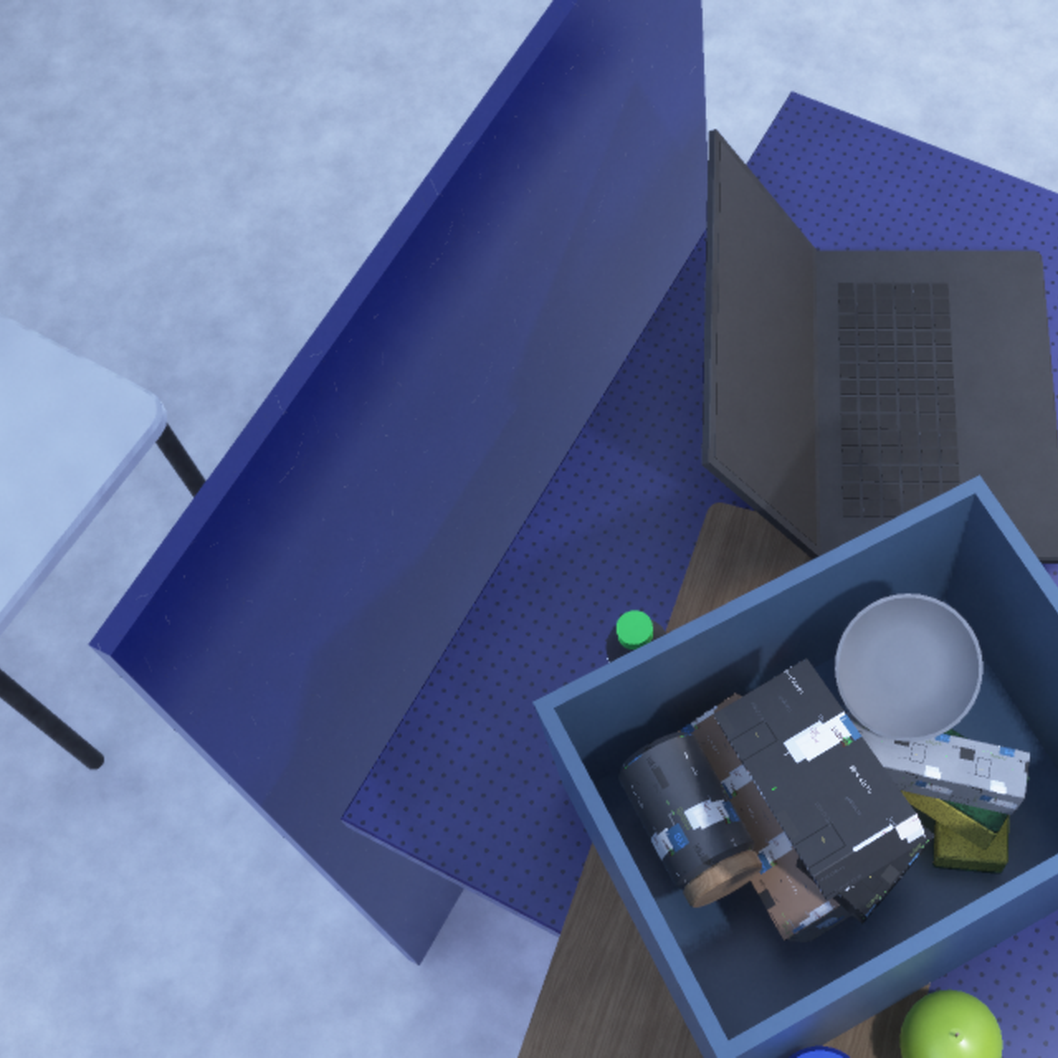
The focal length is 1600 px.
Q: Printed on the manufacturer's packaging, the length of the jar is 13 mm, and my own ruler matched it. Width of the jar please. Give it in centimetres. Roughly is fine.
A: 7 cm
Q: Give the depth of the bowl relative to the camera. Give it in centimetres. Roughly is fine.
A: 130 cm
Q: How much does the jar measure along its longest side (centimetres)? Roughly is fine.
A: It looks closer to 13 cm, so I'd double-check that 13 mm.
